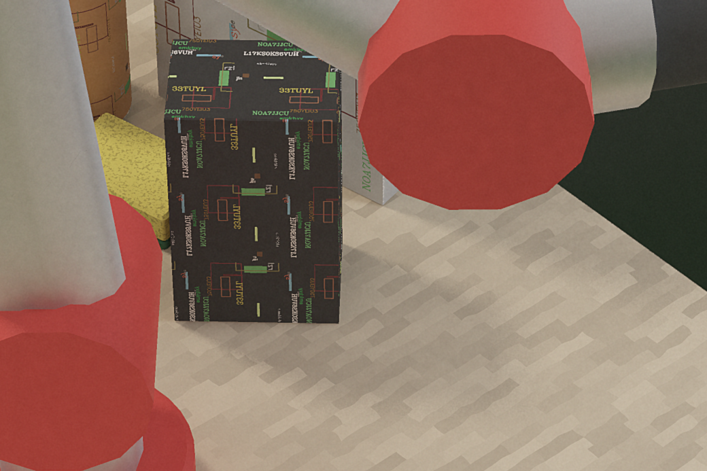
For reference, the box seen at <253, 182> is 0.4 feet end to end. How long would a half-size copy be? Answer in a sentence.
It works out to 0.2 feet.

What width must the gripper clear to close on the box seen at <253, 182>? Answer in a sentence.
The width across the box seen at <253, 182> works out to 0.2 feet.

